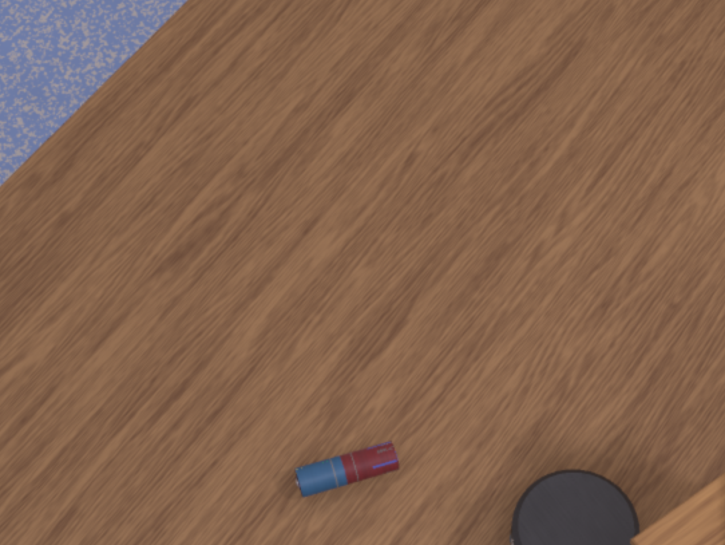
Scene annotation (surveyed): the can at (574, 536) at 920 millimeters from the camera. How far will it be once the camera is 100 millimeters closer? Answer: 820 millimeters.
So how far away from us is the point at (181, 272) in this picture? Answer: 1057 millimeters.
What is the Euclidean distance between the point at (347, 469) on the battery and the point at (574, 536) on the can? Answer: 147 millimeters.
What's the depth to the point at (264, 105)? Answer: 1124 millimeters.
